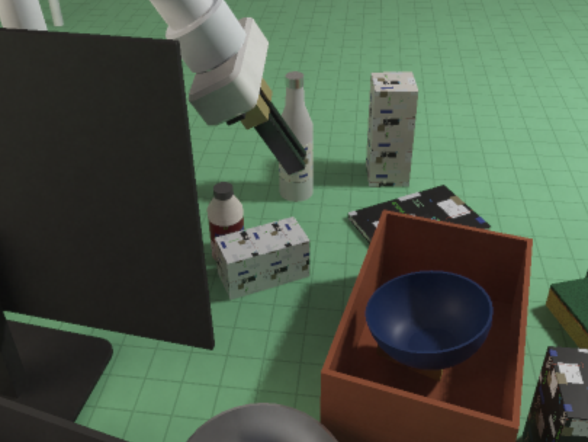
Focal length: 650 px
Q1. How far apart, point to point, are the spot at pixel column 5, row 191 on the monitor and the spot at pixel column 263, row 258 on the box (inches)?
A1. 15.7

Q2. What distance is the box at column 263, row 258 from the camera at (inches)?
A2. 36.9

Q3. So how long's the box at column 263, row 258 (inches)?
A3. 5.4

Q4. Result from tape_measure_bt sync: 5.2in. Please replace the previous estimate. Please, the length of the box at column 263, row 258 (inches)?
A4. 5.2

